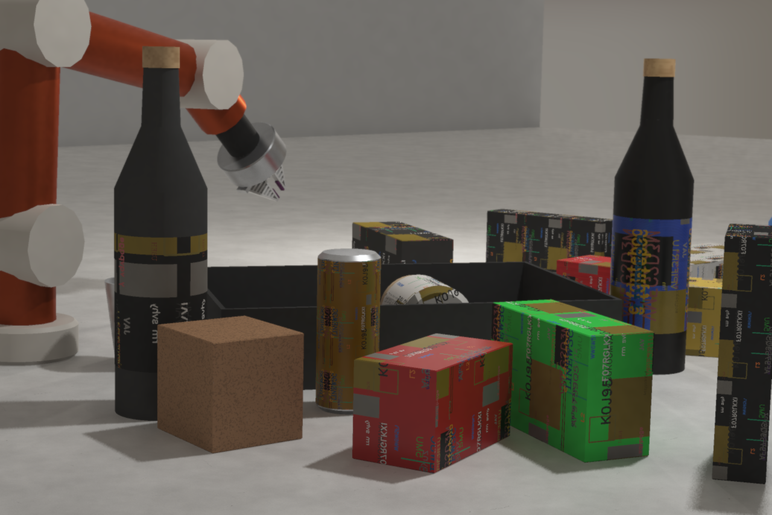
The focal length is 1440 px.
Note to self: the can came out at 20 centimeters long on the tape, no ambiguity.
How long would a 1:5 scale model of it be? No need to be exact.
Going by the figure you gave, it's 4 centimeters.
